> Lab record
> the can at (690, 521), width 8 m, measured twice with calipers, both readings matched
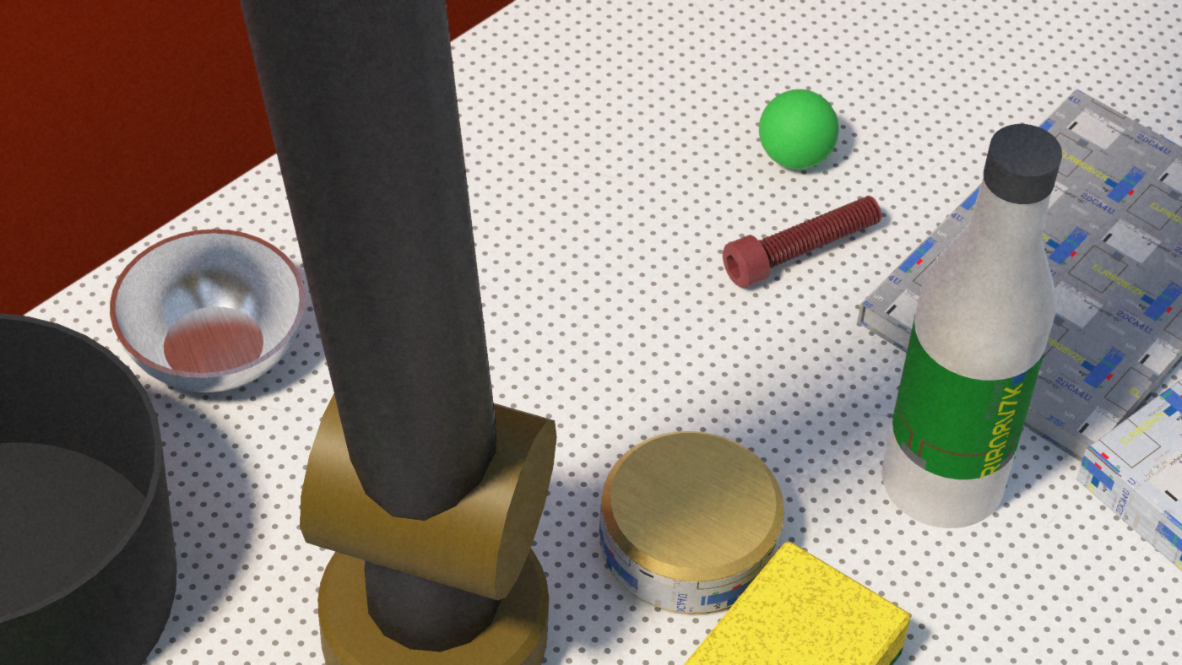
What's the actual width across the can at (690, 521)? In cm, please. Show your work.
8 m can't be right, so I'll go by the picture.
Depth ≈ 111.9 cm
Edges: (600, 510), (780, 533)
Size in the image = sqrt((780 - 600)^2 + (533 - 510)^2) = 181 px
Focal length ≈ 2430 px
Physical size = depth * size in the image / focal length = 111.9 * 181 / 2430 = 8.3 cm
